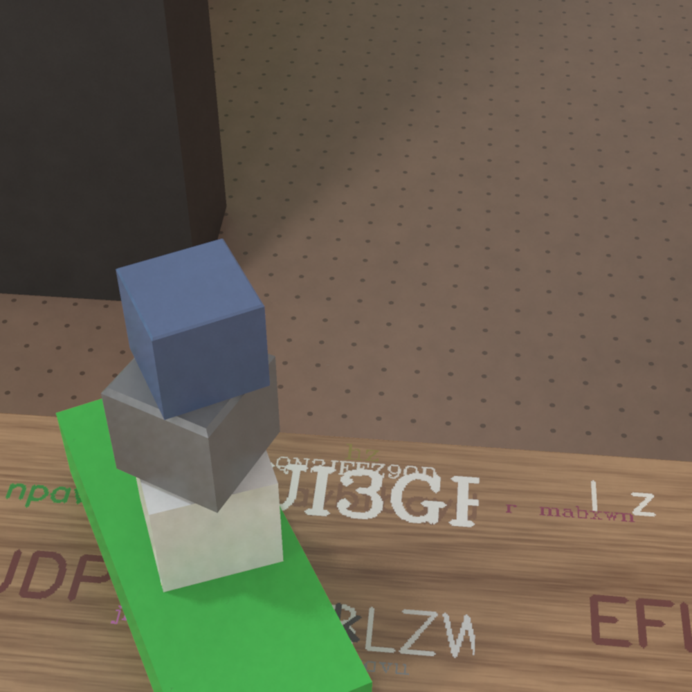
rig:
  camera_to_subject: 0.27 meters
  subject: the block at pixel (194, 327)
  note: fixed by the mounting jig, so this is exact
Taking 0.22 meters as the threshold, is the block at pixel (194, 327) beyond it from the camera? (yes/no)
yes
